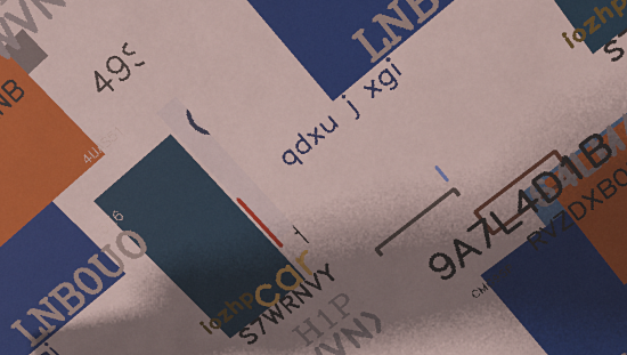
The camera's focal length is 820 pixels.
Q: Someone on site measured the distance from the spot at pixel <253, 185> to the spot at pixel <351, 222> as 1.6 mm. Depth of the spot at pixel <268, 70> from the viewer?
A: Around 12 cm
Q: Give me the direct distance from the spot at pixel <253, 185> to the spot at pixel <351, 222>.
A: I think there's been a mix-up: it looks like 1.6 cm, not 1.6 mm.
